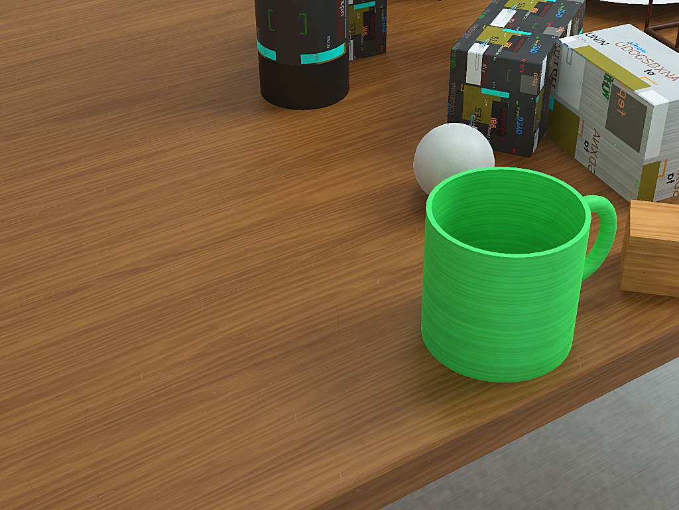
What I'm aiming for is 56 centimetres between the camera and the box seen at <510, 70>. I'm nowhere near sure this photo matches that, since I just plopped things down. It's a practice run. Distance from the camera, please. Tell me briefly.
76 centimetres.
